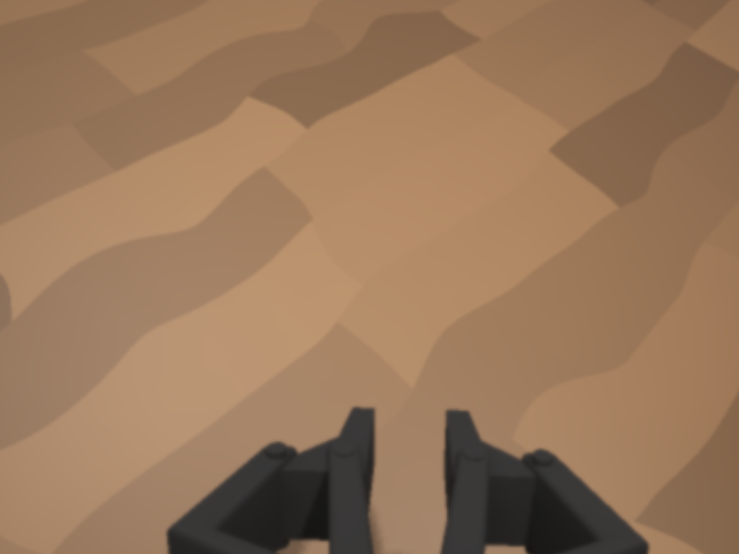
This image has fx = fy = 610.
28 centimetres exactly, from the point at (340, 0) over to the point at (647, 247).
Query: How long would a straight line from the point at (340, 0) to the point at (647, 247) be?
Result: No need to estimate: it's 28 centimetres.
